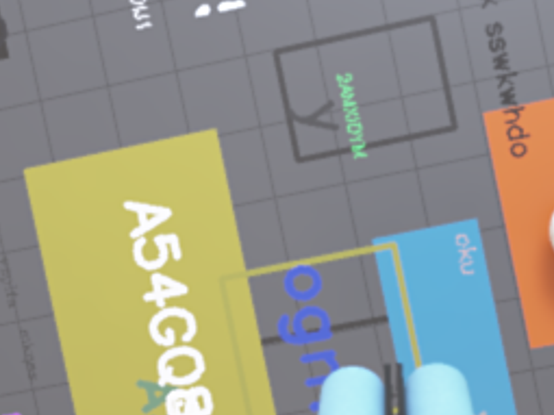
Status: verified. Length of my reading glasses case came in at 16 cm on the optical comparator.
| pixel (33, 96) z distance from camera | 26.6 cm |
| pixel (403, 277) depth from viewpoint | 24.3 cm |
